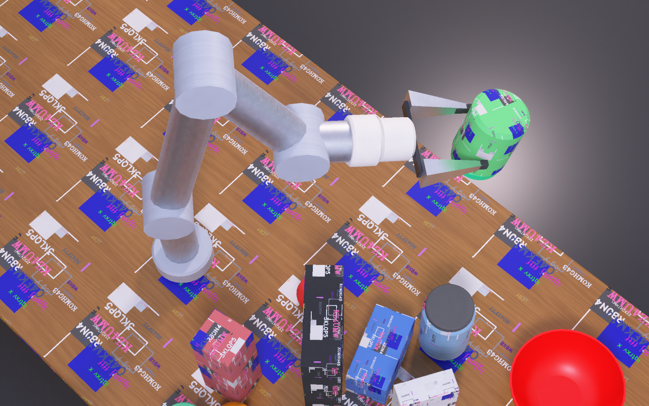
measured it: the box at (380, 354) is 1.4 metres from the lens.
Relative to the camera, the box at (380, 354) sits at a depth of 1.4 metres.
